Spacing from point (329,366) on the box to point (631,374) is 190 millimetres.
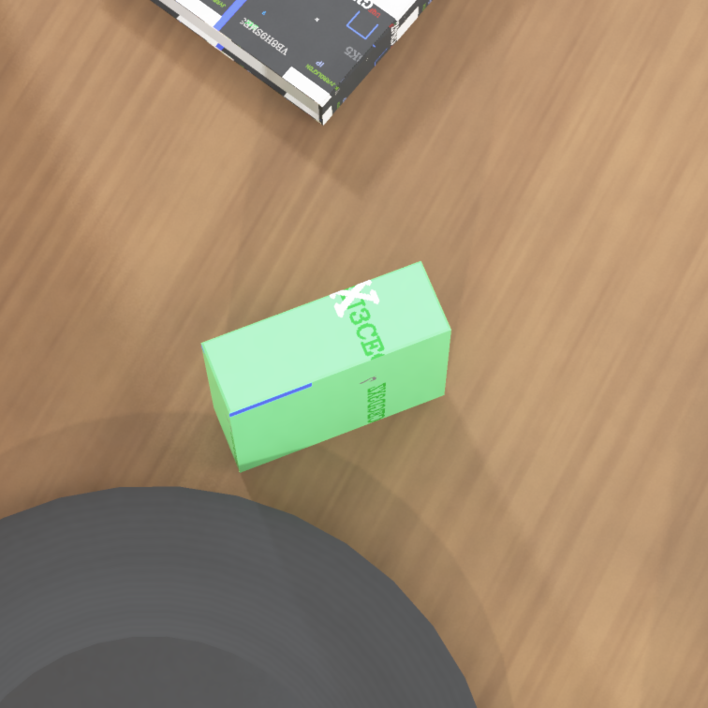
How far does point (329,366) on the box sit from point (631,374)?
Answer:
190 millimetres
